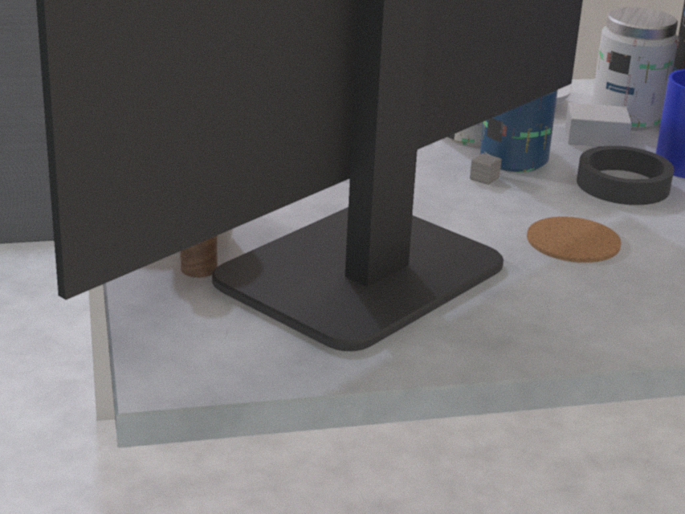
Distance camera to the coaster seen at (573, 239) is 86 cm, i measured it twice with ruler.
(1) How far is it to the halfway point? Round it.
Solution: 43 cm
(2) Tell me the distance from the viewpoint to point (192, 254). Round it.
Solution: 79 cm
